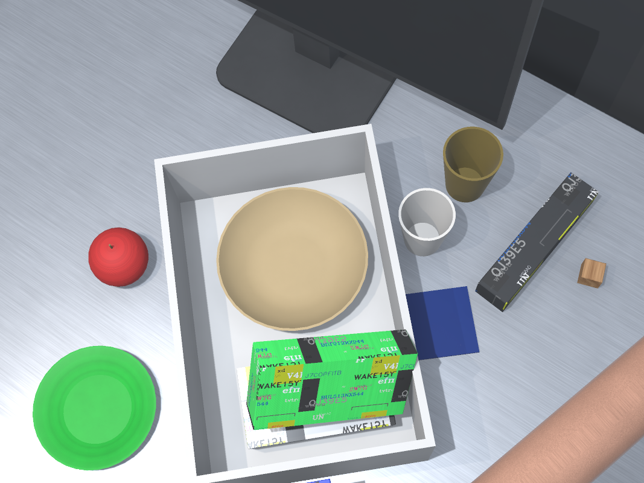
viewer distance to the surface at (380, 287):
1169 mm
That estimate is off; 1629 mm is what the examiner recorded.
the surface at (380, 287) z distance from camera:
1629 mm
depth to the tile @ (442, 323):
1604 mm
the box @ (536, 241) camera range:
1598 mm
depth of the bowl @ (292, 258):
1647 mm
